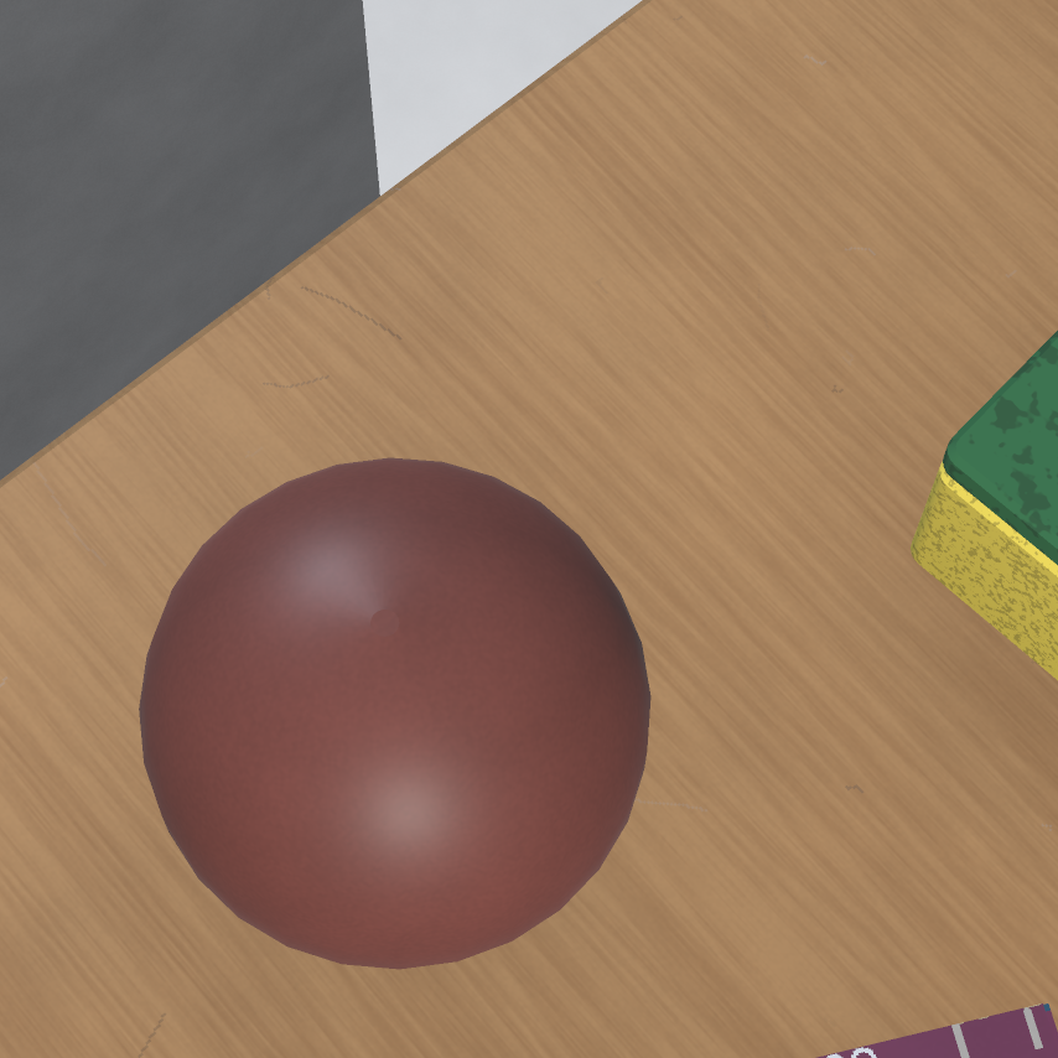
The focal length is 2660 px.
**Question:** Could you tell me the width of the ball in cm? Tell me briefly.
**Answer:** 6.4 centimetres, roughly.

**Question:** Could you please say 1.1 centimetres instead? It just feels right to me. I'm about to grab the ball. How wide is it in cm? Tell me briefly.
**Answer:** I'd put it at 6.4 centimetres.

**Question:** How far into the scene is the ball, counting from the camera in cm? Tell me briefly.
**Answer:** 31.6 centimetres, roughly.

